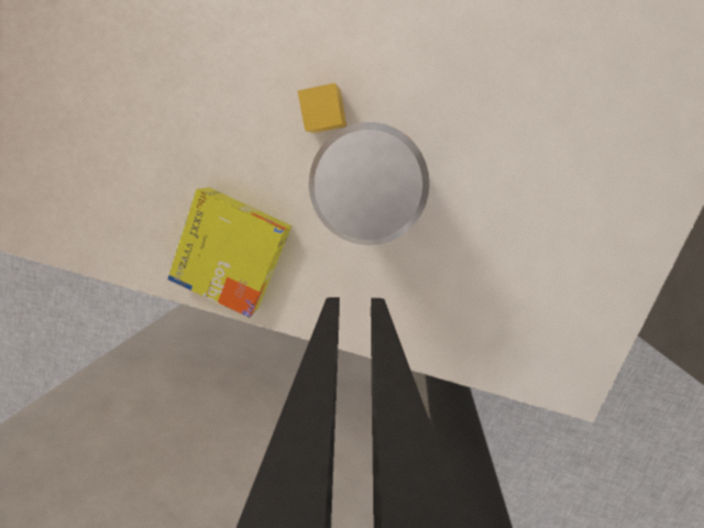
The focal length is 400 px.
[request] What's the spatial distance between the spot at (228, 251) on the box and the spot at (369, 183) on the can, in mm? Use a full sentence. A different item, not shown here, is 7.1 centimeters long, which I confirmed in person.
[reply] The segment joining the spot at (228, 251) on the box and the spot at (369, 183) on the can has a length of 171mm.
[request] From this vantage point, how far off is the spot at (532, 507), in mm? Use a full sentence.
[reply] Relative to the camera, the spot at (532, 507) sits at a depth of 1492mm.
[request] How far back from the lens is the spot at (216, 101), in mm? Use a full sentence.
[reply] The spot at (216, 101) is at a depth of 330mm.
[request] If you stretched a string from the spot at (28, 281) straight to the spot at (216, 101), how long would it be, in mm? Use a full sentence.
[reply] Measured point to point, the spot at (28, 281) and the spot at (216, 101) are 1617mm apart.
